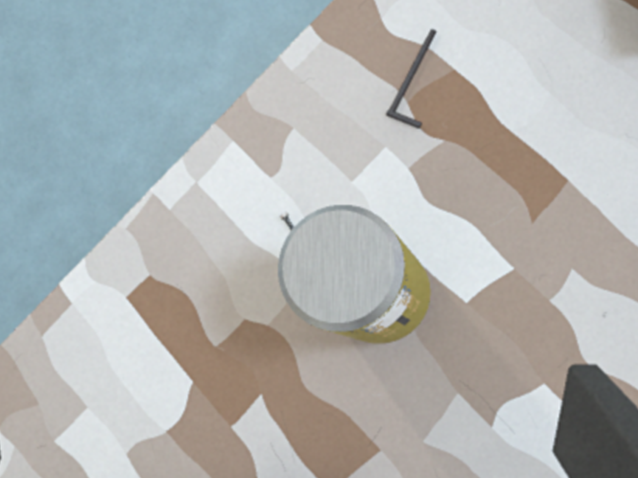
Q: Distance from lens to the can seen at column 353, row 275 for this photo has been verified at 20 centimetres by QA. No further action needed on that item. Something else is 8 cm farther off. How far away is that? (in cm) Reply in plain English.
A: Going by the figure you gave, it's 28 cm.
